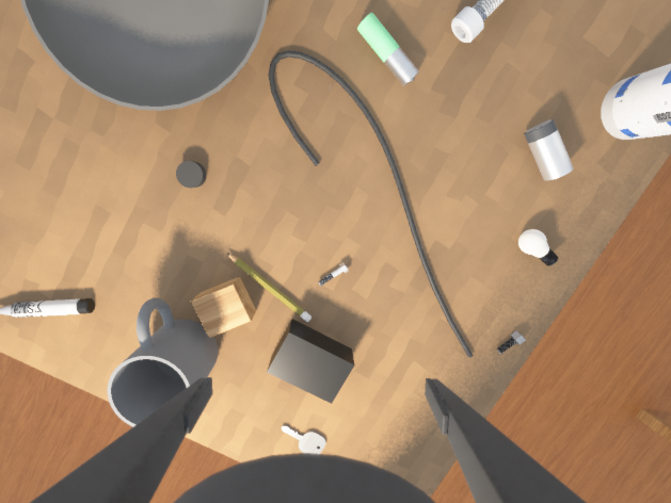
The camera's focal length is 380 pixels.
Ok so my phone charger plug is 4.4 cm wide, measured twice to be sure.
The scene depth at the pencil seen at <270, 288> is 38.3 cm.
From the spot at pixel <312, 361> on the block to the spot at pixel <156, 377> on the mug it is 16.1 cm.
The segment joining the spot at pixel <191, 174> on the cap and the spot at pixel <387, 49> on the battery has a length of 20.9 cm.
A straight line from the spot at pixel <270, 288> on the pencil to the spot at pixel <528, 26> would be 34.5 cm long.
